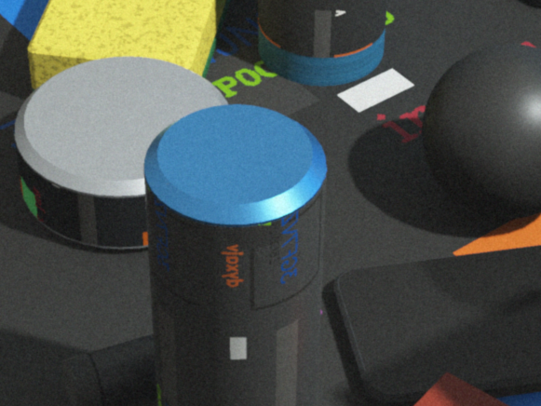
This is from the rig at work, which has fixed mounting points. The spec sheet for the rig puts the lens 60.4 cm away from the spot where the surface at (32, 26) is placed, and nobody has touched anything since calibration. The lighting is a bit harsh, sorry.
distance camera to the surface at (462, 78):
50.6 cm
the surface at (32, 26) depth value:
60.4 cm
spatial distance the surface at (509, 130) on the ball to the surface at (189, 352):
13.6 cm
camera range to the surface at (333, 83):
57.9 cm
